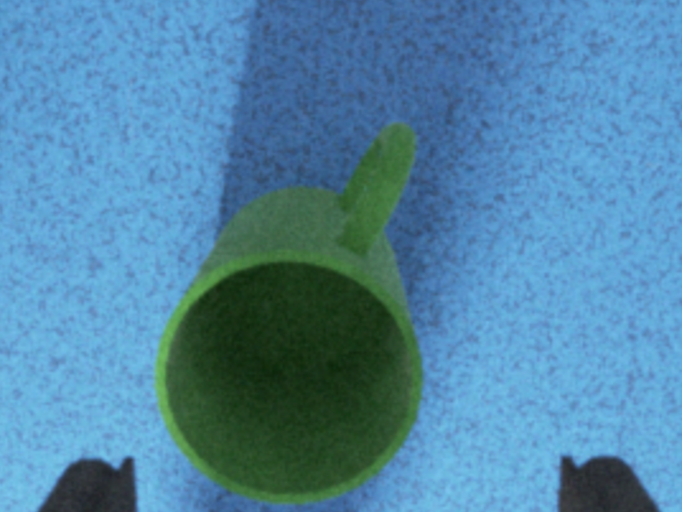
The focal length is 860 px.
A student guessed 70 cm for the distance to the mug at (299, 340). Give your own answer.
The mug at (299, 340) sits 33 cm from the camera.
